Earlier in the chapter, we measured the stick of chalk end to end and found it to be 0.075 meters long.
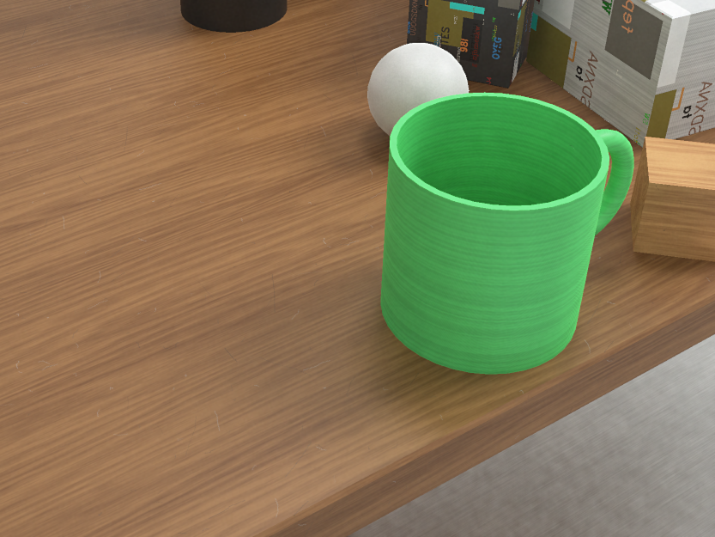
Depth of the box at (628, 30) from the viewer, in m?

approx. 0.59 meters

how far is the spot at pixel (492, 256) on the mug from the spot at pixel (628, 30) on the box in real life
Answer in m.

approx. 0.23 meters

